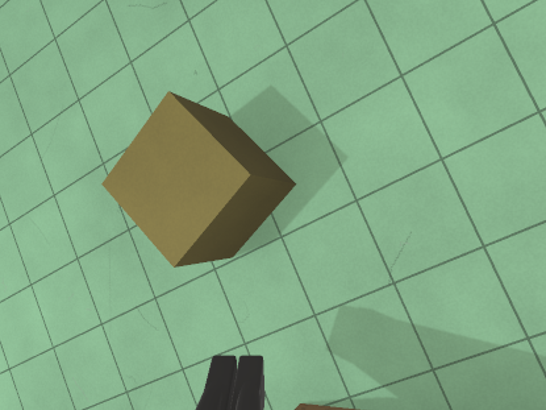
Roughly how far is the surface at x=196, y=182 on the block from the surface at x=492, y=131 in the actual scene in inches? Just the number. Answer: 3.7
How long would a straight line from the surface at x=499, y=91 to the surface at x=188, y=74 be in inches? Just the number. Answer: 4.5
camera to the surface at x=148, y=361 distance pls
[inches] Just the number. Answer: 7.6
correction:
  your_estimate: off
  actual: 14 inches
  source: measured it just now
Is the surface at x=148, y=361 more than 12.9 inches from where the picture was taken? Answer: yes
